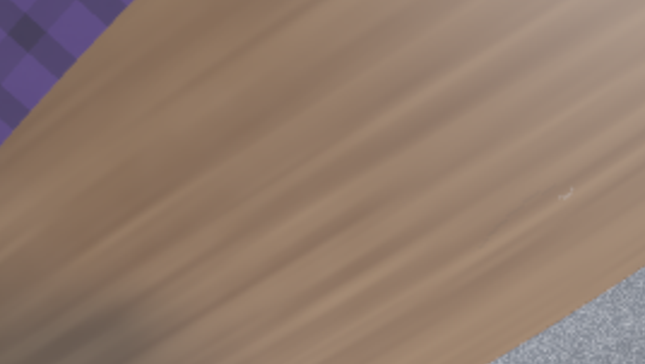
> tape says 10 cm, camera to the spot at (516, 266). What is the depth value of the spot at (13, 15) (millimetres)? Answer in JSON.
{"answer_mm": 77}
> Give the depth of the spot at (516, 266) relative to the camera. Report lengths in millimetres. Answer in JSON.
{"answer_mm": 100}
